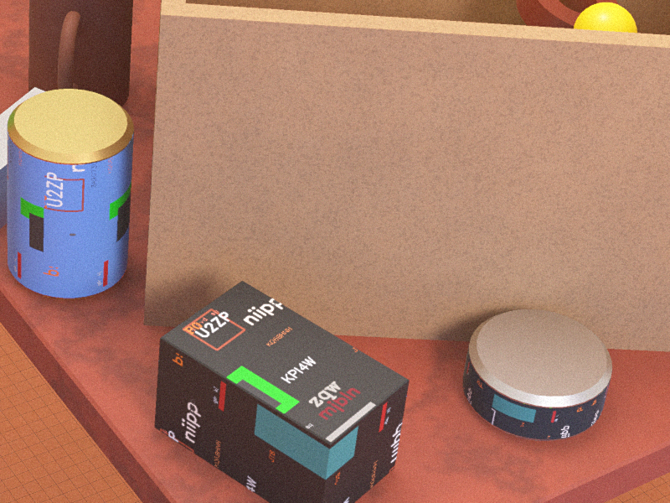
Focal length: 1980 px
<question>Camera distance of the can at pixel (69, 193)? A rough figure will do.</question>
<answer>~115 centimetres</answer>
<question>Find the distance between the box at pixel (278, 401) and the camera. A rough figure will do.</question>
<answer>~105 centimetres</answer>
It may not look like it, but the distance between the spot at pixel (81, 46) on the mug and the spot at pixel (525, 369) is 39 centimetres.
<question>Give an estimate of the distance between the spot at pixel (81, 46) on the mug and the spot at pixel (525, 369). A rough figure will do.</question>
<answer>39 centimetres</answer>
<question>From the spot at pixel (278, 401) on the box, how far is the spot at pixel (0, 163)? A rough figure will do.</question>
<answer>~29 centimetres</answer>
